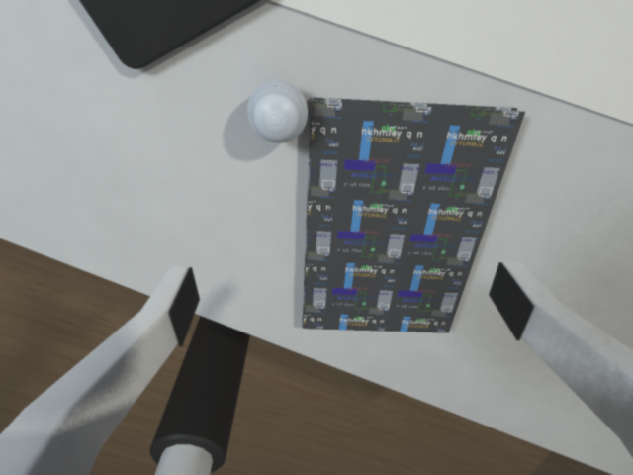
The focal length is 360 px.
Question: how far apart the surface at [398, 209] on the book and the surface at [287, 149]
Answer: roughly 9.2 centimetres

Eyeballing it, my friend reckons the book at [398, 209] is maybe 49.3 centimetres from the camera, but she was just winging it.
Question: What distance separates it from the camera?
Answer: Looks like 26.6 centimetres.

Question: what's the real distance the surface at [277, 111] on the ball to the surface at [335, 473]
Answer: Just about 193 centimetres.

